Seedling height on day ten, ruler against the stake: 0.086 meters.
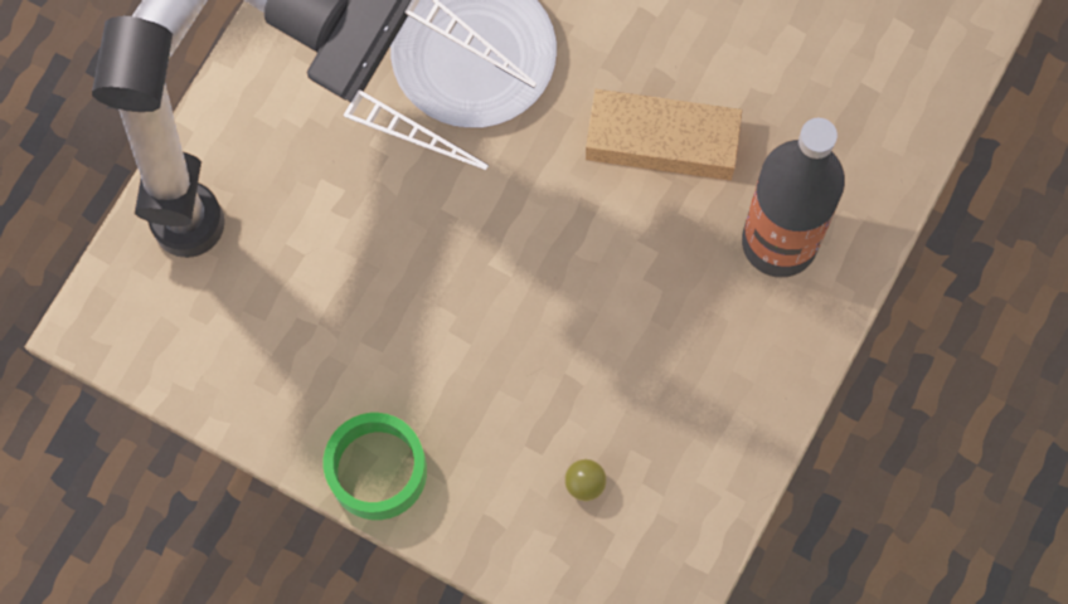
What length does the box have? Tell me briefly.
0.14 meters.
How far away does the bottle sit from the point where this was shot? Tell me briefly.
About 1.79 meters from the camera.
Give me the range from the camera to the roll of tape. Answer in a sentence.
It's about 1.92 meters away.
